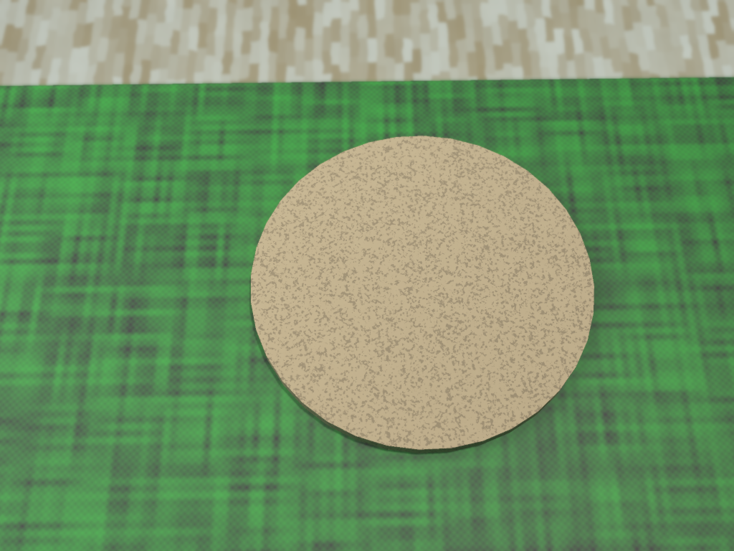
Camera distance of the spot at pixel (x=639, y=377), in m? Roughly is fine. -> about 0.24 m
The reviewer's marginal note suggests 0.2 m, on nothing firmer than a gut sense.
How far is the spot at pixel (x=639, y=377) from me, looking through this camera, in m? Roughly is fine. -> about 0.24 m
